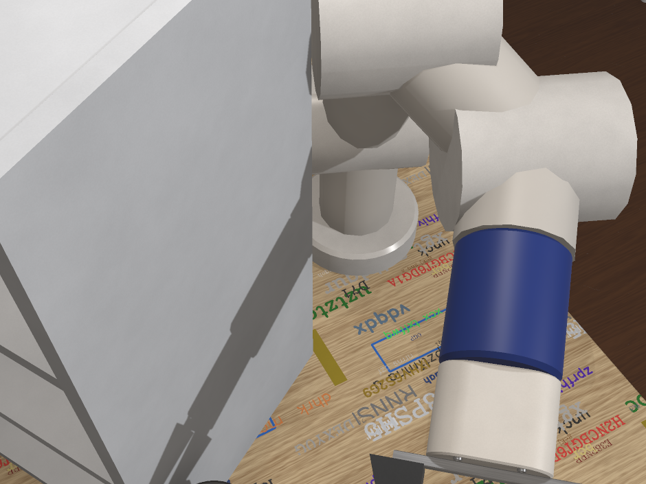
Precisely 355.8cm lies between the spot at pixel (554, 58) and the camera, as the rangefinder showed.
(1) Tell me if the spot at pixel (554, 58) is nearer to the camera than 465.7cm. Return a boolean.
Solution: true
